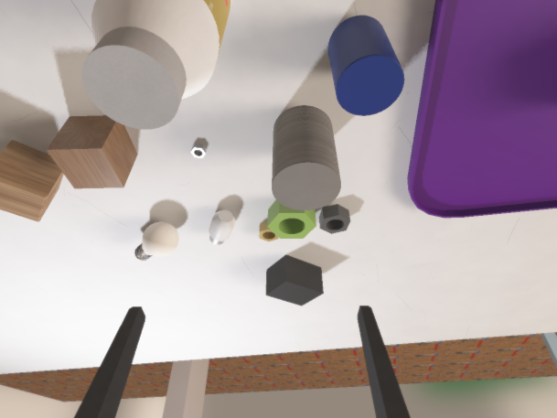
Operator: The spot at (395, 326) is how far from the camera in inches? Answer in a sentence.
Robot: The camera sees the spot at (395, 326) at a depth of 21.3 inches.
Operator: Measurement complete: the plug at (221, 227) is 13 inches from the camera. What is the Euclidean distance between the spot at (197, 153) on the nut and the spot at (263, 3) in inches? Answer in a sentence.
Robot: The 3D distance between the spot at (197, 153) on the nut and the spot at (263, 3) comes to 5.1 inches.
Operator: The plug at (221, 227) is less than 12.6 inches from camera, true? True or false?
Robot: False.
